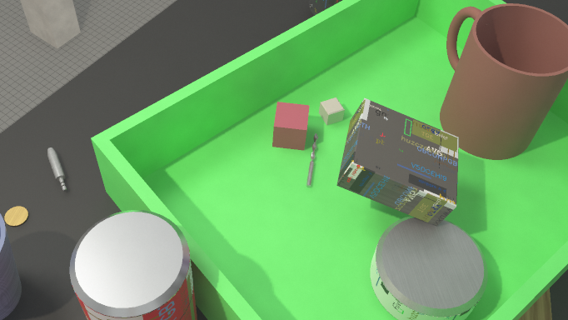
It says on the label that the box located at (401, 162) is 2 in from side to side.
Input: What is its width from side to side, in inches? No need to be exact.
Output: 2 in
